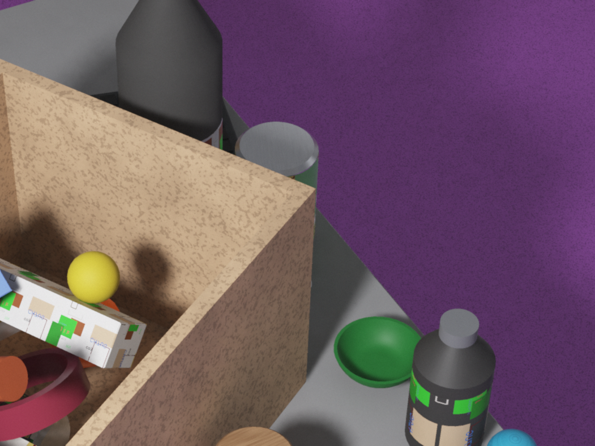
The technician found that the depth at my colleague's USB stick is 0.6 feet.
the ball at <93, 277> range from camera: 4 feet.
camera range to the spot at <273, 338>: 4.2 feet.
